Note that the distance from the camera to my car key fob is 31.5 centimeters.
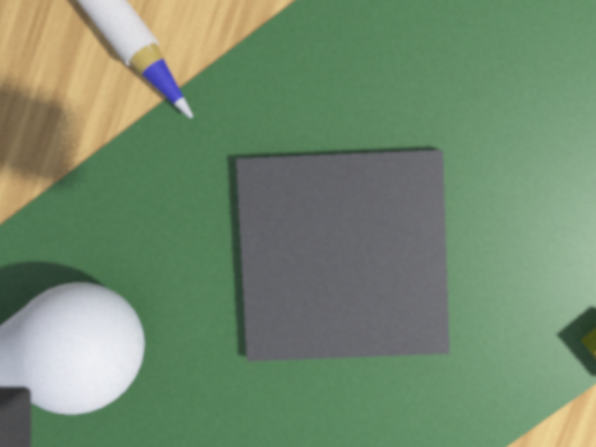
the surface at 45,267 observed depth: 33 centimeters
